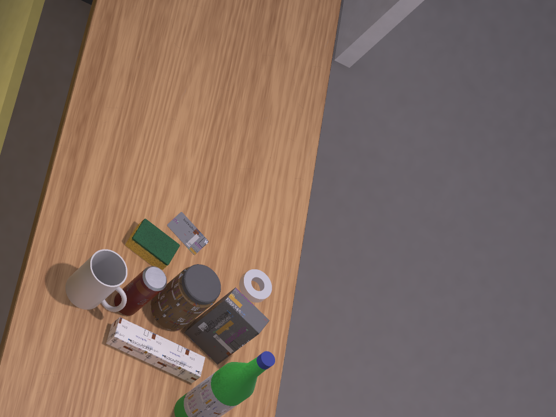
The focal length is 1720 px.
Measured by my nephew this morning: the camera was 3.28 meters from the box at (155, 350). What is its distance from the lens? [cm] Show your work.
Distance from the camera ≈ 328.0 cm (your figure)
Answer: 328.0 cm
